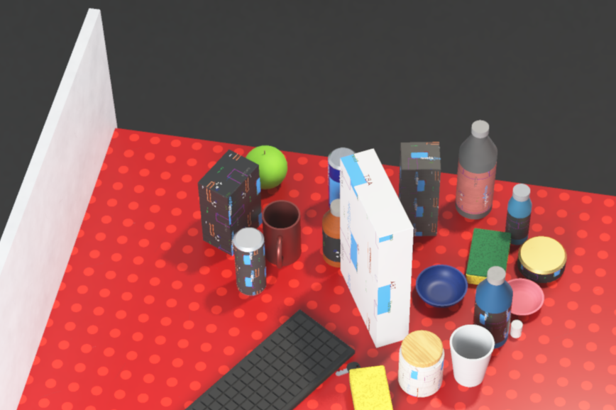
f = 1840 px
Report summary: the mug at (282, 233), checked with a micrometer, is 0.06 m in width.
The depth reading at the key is 2.9 m.
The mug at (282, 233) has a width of 0.06 m.
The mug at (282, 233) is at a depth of 2.97 m.
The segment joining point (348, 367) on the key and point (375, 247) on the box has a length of 0.25 m.
